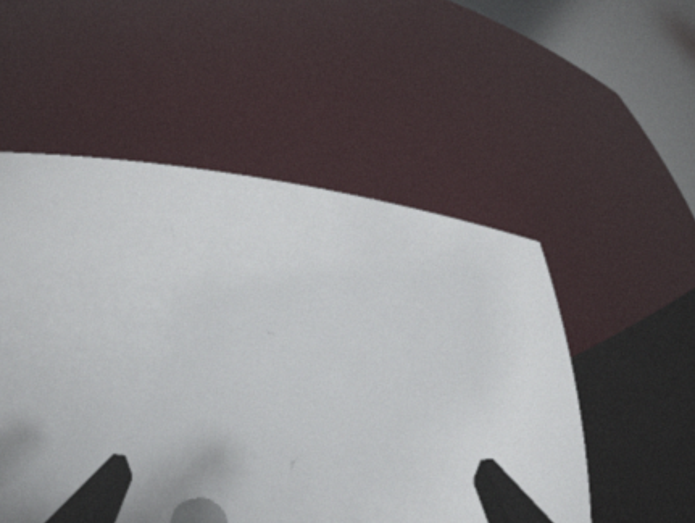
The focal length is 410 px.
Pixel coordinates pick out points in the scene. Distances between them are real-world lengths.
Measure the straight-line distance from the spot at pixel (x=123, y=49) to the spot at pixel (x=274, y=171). 1136mm
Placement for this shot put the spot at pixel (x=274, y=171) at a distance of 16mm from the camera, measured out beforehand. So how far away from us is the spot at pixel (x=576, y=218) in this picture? 2142mm
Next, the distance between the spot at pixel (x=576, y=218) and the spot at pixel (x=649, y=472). 2044mm
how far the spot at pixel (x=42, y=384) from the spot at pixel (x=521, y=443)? 248mm
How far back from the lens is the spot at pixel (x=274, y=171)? 16mm can't be right. It looks like about 1512mm.
